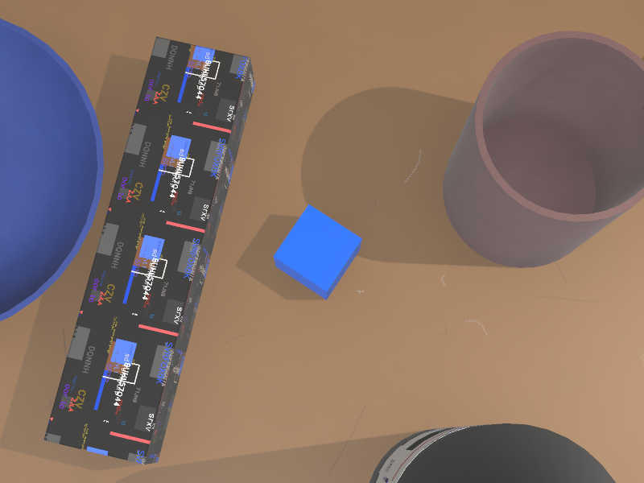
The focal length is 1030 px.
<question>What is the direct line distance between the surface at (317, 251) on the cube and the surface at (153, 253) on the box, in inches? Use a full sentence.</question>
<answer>The direct distance between the surface at (317, 251) on the cube and the surface at (153, 253) on the box works out to 3.1 inches.</answer>
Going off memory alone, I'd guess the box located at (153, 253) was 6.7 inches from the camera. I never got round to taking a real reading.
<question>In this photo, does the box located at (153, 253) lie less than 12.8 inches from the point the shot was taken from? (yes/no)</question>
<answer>No</answer>
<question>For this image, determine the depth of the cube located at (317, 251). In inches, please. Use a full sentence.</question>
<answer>Measured from the camera, the cube located at (317, 251) is 19.4 inches away.</answer>
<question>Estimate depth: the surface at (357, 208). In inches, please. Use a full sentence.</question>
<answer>The surface at (357, 208) sits 20.8 inches from the camera.</answer>
